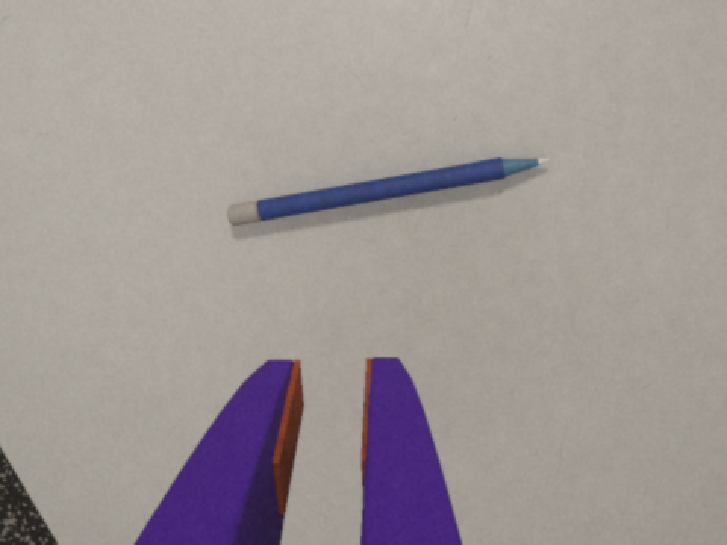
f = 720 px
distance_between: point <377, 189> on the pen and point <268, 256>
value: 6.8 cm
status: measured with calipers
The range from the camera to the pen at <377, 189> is 32.9 cm.
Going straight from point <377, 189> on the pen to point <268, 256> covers 6.8 cm.
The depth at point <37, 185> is 35.2 cm.
